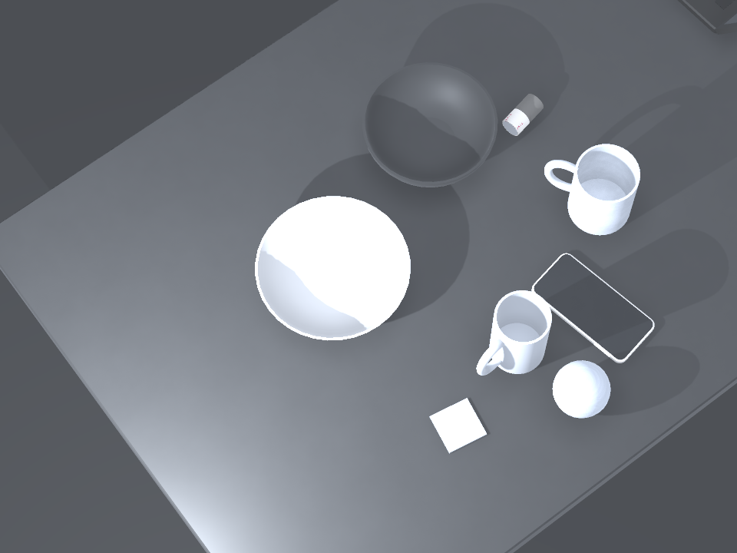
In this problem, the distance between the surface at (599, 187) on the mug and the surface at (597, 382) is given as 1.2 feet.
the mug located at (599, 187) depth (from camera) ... 9.6 feet
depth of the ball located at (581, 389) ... 8.9 feet
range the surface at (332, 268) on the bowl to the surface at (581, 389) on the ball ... 1.5 feet
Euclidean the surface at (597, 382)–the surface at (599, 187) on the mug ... 1.2 feet
